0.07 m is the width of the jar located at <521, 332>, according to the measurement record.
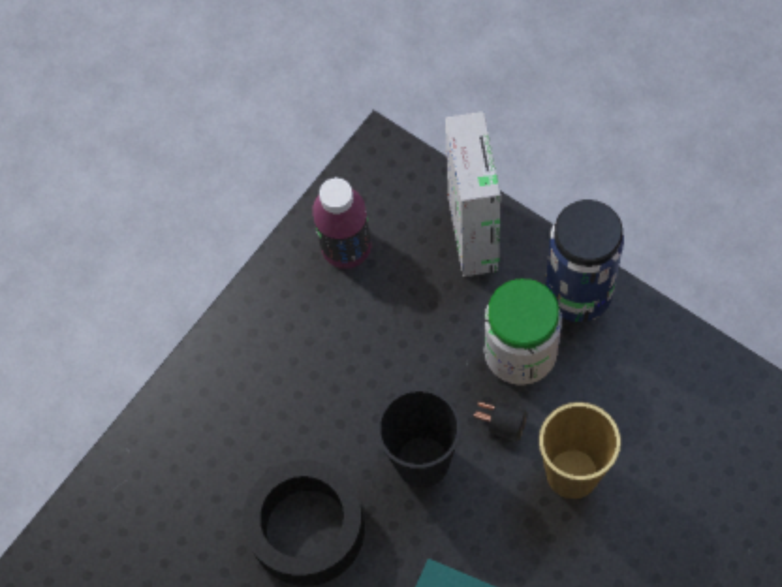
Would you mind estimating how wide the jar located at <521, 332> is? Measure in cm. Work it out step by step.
Physical span ≈ 7.0 cm (your figure)
So the width is 7.0 cm.
